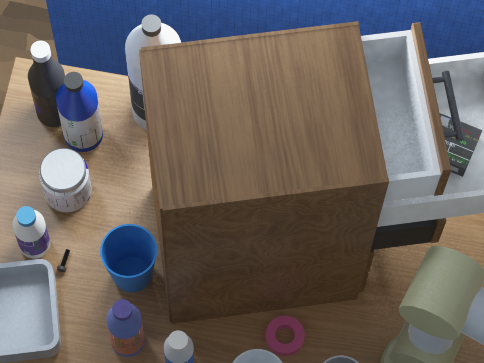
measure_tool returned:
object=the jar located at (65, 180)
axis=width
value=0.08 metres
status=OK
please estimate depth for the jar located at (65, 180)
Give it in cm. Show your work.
True size = 8.0 cm, as given
Edge pixels: (41, 186), (89, 174)
Size in the image = √((89 - 41)² + (186 - 174)²) = 49 px
Focal length ≈ 1580 px
Depth = focal length × true size / size in the image = 1580 × 8.0 / 49 = 258.0 cm
